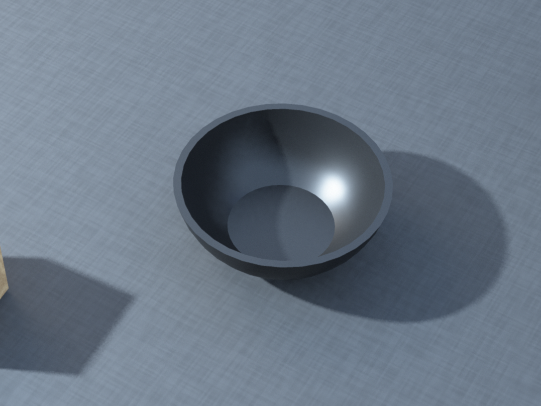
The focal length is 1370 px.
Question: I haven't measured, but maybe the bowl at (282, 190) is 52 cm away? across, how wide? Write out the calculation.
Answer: Distance from the camera: about 51.4 cm
Opposite edges: (174, 191), (392, 191)
Size in pixels = 392 - 174 = 218 px
Actual size = distance from the camera * size in pixels / focal length = 51.4 * 218 / 1370 = 8.2 cm
